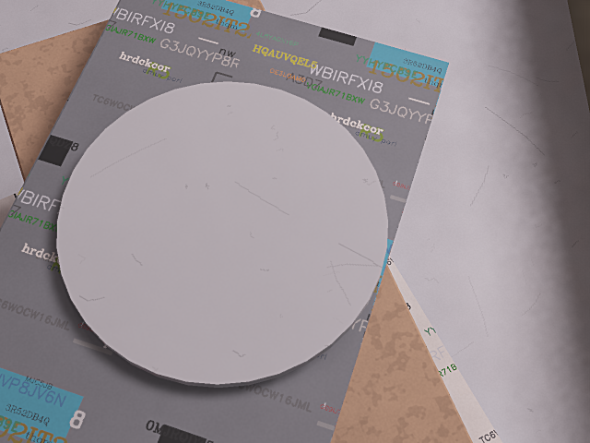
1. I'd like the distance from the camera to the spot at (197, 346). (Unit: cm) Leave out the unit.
25.2
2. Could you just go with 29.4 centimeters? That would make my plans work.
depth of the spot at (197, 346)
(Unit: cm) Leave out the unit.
25.2
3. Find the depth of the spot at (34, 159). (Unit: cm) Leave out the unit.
30.1
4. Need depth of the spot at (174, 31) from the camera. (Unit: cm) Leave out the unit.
30.2
